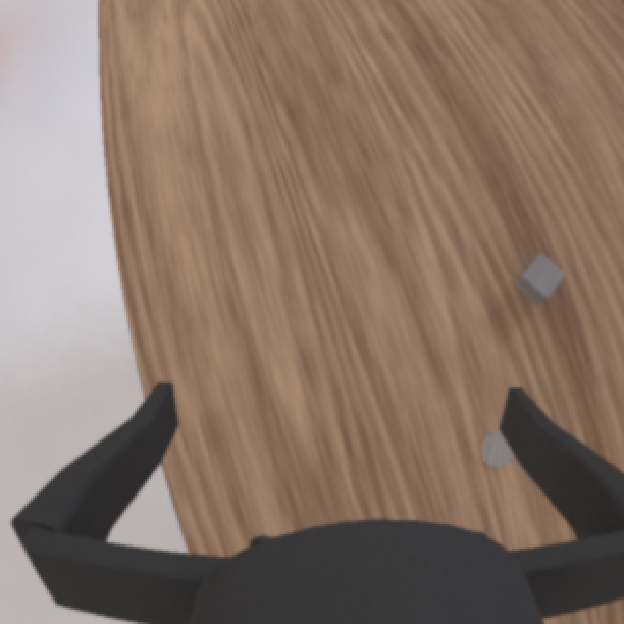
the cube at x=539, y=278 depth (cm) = 21.3
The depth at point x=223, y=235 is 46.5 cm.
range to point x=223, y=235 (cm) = 46.5
